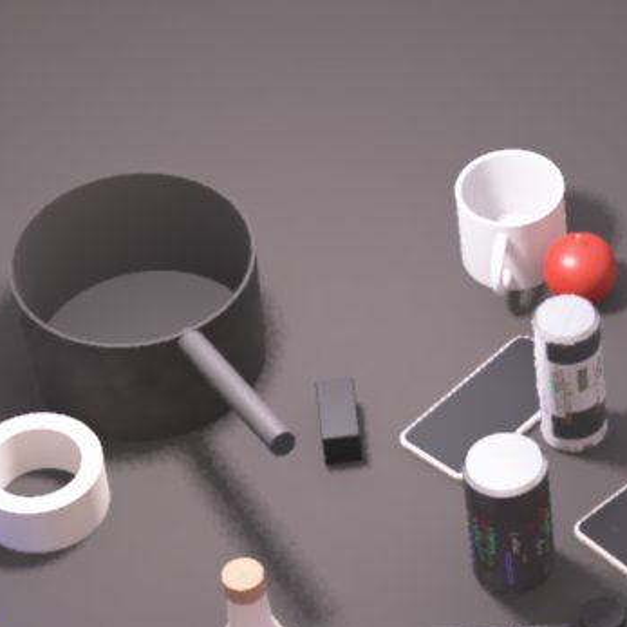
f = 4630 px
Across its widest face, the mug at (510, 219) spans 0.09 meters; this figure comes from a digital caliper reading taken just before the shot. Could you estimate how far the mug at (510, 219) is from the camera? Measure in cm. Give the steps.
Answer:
Physical span = 9.0 cm (from the question)
Endpoints: (459, 227), (564, 217)
Span in the image = sqrt((564 - 459)^2 + (227 - 217)^2) = 105 px
Distance from the camera = focal length * physical span / span in the image = 4630 * 9.0 / 105 = 396.9 cm
